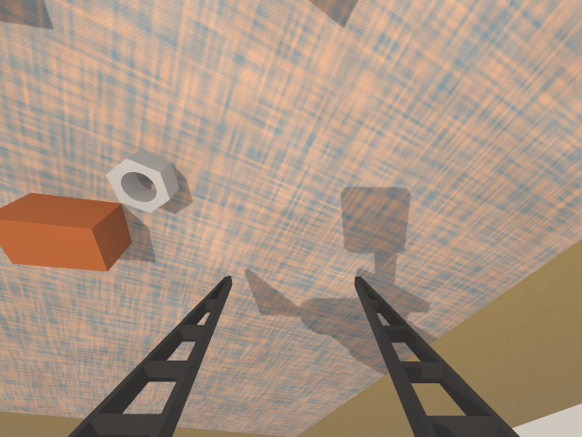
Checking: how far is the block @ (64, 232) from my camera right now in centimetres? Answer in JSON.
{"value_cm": 11.2}
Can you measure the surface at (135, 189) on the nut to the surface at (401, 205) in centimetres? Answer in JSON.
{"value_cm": 15.2}
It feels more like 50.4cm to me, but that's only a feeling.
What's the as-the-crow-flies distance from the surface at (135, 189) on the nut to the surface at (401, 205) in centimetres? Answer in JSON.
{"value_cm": 15.2}
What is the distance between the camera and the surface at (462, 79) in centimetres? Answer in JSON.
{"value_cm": 10.5}
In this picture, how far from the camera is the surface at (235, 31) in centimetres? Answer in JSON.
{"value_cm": 9.2}
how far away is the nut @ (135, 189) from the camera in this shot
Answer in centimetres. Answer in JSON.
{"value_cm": 12.1}
